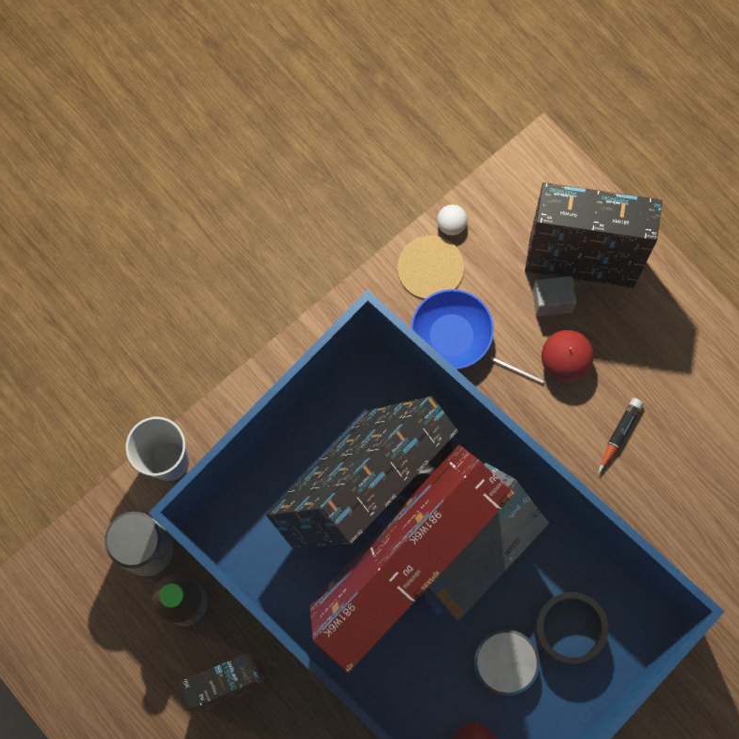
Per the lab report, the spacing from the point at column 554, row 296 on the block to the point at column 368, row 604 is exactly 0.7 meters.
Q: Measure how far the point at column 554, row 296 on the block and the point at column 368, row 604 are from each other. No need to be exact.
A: 0.7 meters
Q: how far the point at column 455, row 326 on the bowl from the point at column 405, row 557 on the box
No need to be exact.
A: 0.6 meters
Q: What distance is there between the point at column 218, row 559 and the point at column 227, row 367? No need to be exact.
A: 1 meter
